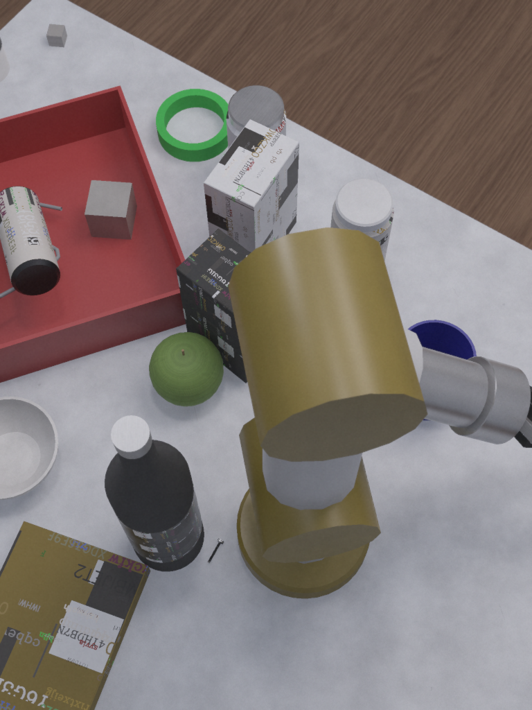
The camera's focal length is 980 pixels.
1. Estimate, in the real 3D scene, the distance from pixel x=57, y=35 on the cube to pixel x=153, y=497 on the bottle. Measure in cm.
~74.3 centimeters
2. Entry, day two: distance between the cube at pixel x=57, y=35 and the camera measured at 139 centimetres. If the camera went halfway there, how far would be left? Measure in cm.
69.5 centimeters
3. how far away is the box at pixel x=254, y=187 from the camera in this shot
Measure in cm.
~109.9 centimeters
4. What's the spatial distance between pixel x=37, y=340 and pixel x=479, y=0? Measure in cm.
~179.7 centimeters
